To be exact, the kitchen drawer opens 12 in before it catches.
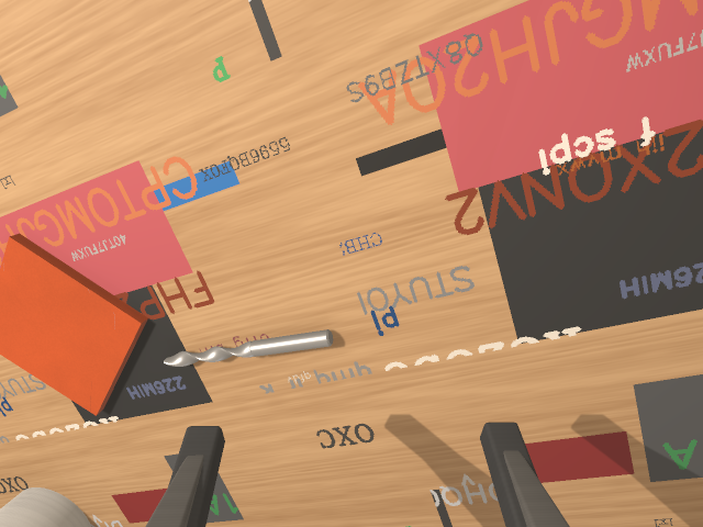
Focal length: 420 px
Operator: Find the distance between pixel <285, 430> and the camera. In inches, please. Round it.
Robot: Depth: 7 in.
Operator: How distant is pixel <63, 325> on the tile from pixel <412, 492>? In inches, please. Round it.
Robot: 6 in or so.
